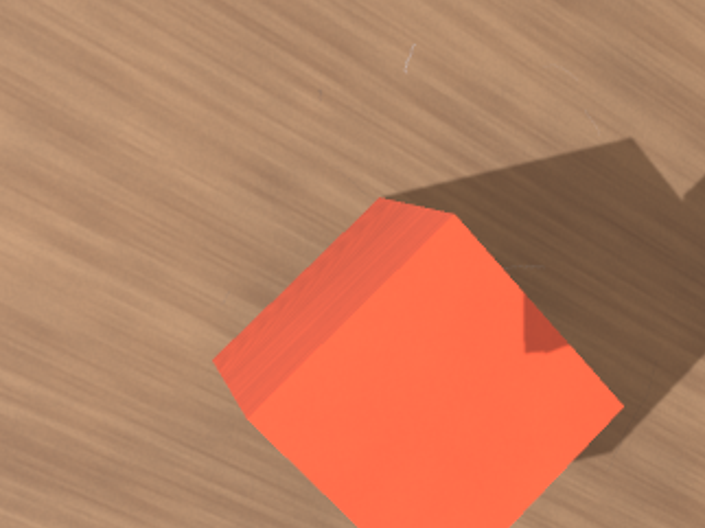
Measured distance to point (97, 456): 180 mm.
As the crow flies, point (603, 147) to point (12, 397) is 109 mm.
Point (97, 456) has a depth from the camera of 180 mm.
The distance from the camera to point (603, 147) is 195 mm.
